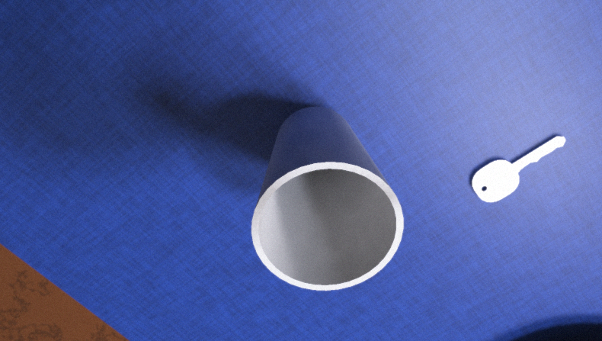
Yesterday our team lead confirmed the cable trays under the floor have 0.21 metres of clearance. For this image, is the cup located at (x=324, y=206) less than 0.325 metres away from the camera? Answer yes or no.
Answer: Yes
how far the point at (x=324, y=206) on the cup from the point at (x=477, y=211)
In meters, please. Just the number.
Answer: 0.112
